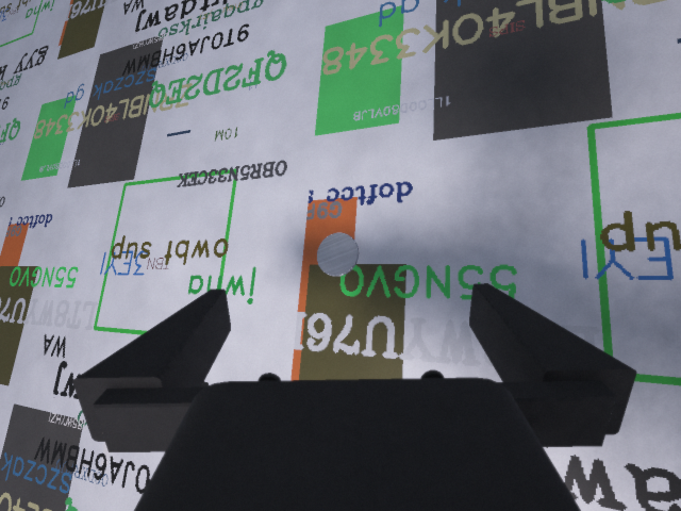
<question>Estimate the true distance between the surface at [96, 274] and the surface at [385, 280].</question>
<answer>Around 22 centimeters.</answer>
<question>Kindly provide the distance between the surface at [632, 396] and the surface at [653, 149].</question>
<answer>Straight line: 10.2 centimeters.</answer>
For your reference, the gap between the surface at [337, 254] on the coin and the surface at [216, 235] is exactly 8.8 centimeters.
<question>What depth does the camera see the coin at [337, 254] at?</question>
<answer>That's 20.1 centimeters.</answer>
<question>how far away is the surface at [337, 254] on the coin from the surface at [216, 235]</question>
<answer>8.8 centimeters</answer>
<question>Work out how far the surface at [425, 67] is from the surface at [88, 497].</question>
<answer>I get 32.7 centimeters.</answer>
